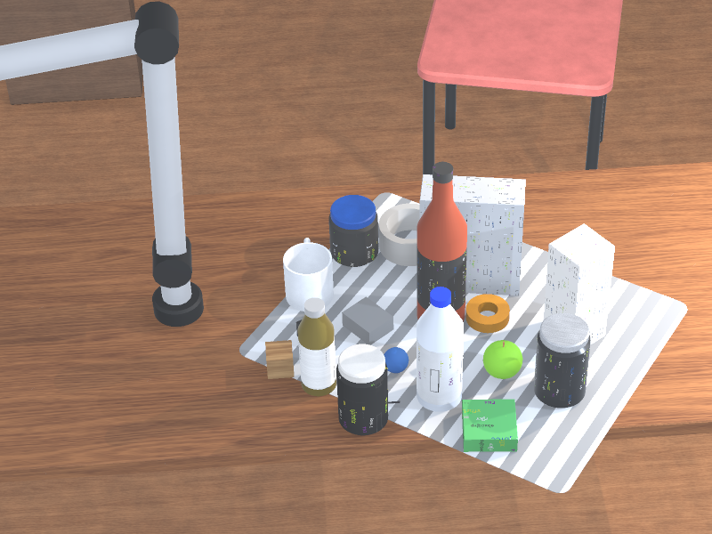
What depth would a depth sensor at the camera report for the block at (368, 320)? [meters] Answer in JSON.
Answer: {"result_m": 2.6}
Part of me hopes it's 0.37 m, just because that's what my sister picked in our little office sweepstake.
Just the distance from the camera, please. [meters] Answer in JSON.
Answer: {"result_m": 2.6}
